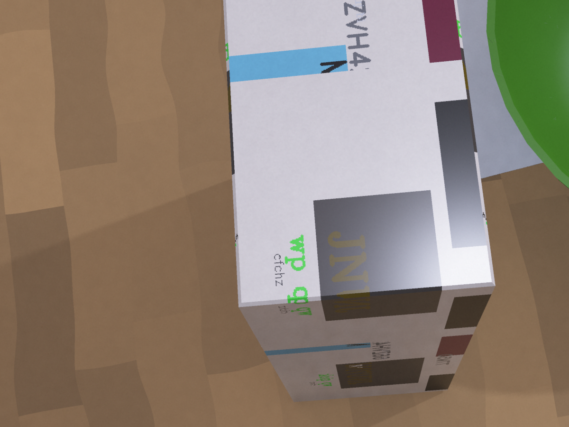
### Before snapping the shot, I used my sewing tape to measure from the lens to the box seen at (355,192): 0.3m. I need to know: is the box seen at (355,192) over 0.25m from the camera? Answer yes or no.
yes

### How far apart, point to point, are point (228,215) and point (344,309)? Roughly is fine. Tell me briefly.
The Euclidean distance from point (228,215) to point (344,309) measures 0.23m.

